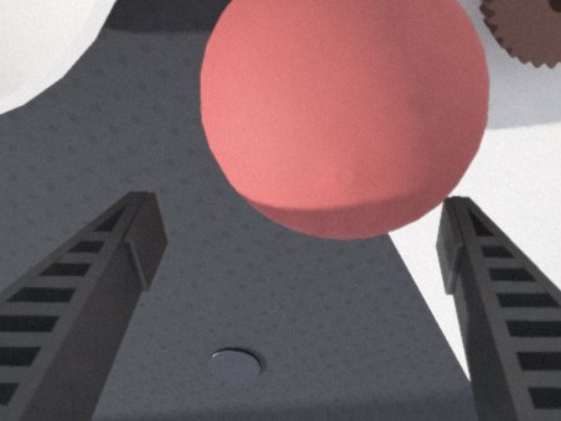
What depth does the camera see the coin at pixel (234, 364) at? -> roughly 0.24 m
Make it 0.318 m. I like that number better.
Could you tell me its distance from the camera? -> roughly 0.24 m
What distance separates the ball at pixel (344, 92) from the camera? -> roughly 0.087 m
